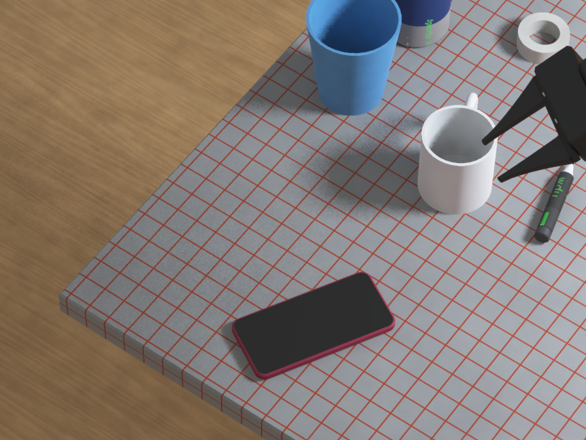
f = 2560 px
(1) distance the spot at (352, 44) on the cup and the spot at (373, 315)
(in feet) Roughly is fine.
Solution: 1 ft
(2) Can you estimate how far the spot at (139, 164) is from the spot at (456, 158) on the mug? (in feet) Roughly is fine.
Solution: 3 ft
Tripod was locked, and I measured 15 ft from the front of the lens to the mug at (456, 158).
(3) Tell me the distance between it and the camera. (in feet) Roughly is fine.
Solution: 15 ft
